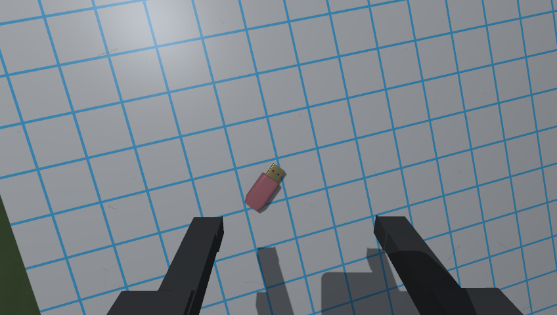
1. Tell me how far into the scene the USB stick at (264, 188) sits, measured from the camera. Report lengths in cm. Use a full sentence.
The camera depth at the USB stick at (264, 188) is 23.6 cm.
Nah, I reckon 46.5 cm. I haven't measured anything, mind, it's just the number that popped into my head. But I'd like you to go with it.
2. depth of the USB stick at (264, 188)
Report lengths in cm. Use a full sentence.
The z-distance from the camera to the USB stick at (264, 188) is 23.6 cm.
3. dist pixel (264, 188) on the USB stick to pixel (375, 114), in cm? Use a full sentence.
The 3D distance between pixel (264, 188) on the USB stick and pixel (375, 114) comes to 12.3 cm.
